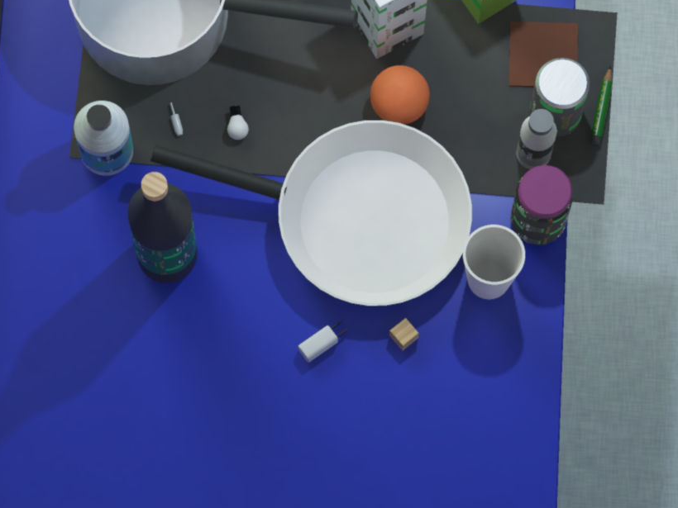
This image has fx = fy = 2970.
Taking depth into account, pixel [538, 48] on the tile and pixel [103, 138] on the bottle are 0.58m apart.
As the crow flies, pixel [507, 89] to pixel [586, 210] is 0.88m.
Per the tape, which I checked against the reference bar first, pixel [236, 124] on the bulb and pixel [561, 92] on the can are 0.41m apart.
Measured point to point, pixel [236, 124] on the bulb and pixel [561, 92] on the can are 0.41m apart.
